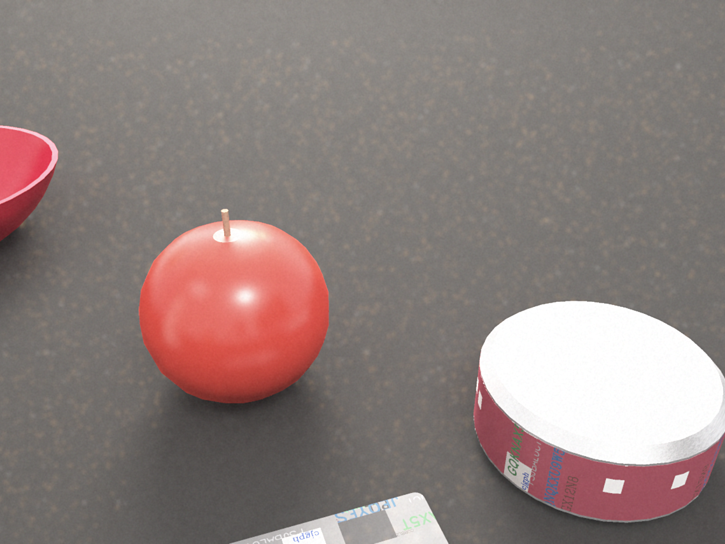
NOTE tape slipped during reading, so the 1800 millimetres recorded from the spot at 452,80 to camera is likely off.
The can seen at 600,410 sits 229 millimetres from the camera.
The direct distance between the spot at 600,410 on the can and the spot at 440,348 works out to 94 millimetres.
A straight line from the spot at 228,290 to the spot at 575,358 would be 124 millimetres long.
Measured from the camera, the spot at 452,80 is 638 millimetres away.
